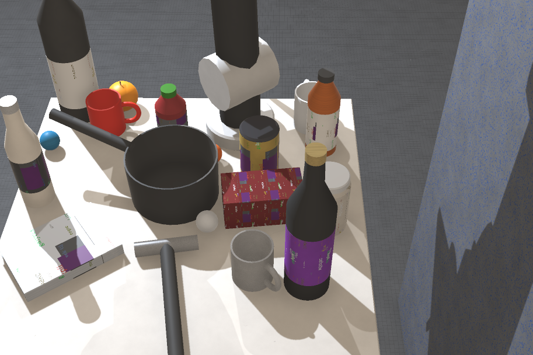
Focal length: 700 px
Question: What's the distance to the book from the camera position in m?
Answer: about 1.21 metres

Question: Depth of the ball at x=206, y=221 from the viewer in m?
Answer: about 1.23 metres

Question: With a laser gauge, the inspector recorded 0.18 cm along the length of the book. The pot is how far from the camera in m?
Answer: about 1.37 metres

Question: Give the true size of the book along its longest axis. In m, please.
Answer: Roughly 0.18 metres. The 0.18 cm figure must have the wrong number or unit.

